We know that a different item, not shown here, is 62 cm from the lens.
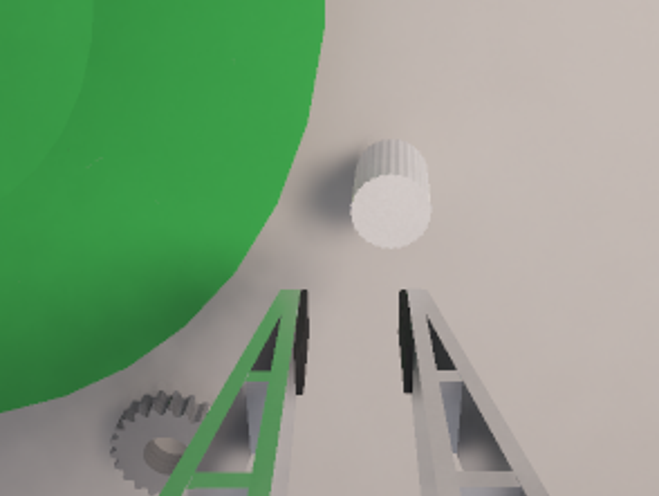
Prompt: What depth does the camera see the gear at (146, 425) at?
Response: Roughly 20.7 cm from the viewpoint.

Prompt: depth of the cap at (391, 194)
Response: The camera is 15.6 cm from the cap at (391, 194).

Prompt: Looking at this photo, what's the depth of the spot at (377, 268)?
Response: I'd estimate 18.9 cm.

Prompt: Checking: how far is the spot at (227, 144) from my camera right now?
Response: Maybe 16.5 cm.

